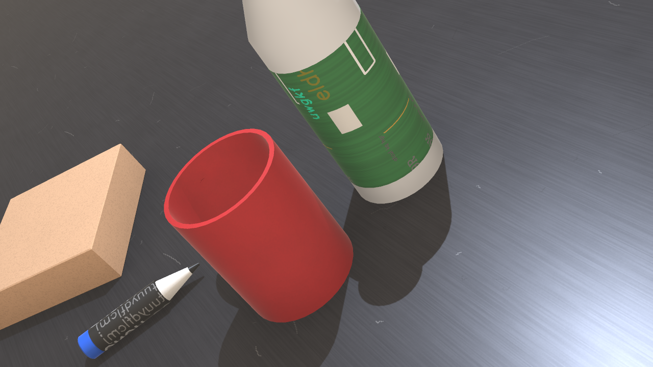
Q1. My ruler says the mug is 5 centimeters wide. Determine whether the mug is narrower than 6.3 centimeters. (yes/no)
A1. Yes

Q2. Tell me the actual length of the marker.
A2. 6.8 centimeters

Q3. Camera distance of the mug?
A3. 29.9 centimeters

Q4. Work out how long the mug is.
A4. 8.2 centimeters

